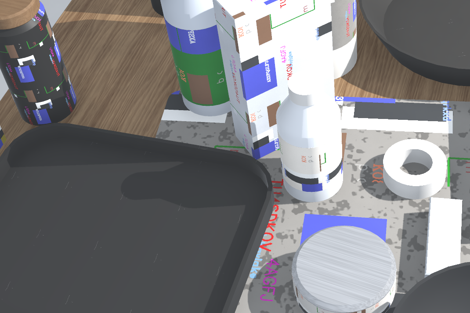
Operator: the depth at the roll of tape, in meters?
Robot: About 0.757 meters from the camera.
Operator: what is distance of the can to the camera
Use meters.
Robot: About 0.676 meters.
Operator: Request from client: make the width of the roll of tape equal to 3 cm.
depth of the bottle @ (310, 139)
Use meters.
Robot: 0.714 meters or so.
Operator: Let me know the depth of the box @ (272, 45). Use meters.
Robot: I'd estimate 0.731 meters.
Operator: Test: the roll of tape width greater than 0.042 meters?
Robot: Yes.
